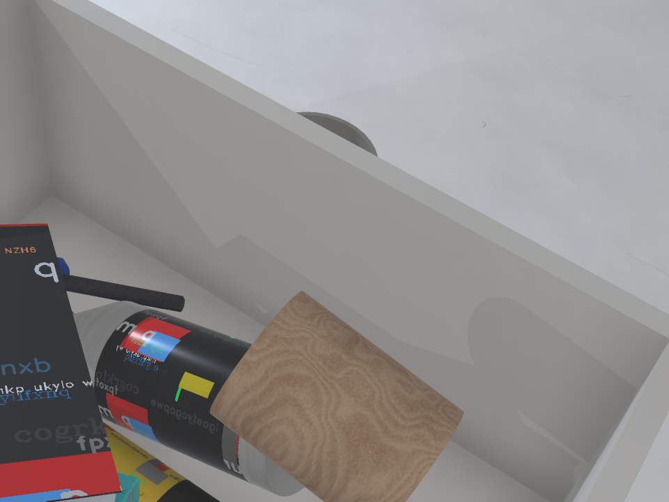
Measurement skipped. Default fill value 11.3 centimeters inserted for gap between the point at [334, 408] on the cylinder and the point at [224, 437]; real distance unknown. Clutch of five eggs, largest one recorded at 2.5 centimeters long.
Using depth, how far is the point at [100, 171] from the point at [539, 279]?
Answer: 28.8 centimeters
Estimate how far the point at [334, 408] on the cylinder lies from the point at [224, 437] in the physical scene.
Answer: 8.9 centimeters
